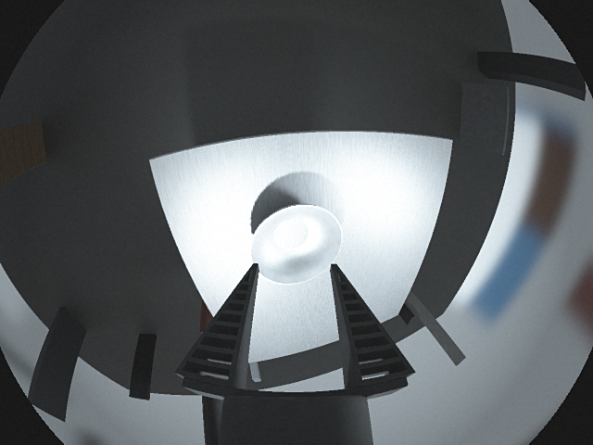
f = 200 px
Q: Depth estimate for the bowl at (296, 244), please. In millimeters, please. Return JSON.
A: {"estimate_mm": 435}
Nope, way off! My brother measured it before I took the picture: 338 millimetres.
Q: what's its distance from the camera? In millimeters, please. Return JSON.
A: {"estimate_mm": 338}
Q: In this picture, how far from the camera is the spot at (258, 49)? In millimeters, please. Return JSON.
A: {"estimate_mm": 649}
